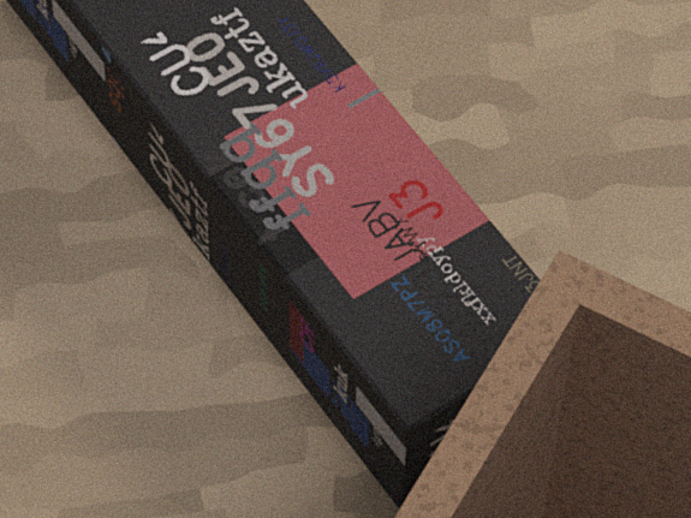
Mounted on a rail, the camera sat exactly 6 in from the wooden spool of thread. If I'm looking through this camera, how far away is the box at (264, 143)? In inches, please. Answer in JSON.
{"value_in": 26.4}
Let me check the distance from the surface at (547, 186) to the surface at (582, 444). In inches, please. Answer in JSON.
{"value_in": 5}
